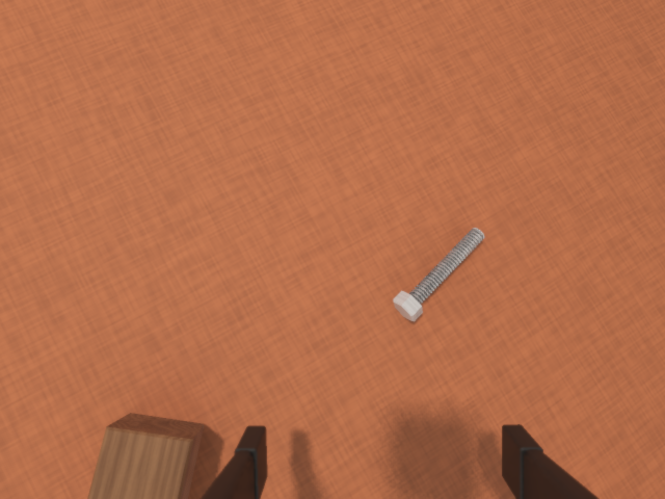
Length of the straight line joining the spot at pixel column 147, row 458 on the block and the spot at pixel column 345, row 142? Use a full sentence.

Going straight from the spot at pixel column 147, row 458 on the block to the spot at pixel column 345, row 142 covers 165mm.

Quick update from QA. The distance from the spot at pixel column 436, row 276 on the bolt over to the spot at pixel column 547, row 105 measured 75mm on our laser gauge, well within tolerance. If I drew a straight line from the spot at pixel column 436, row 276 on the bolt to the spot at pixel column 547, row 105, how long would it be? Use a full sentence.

The direct distance between the spot at pixel column 436, row 276 on the bolt and the spot at pixel column 547, row 105 works out to 75mm.

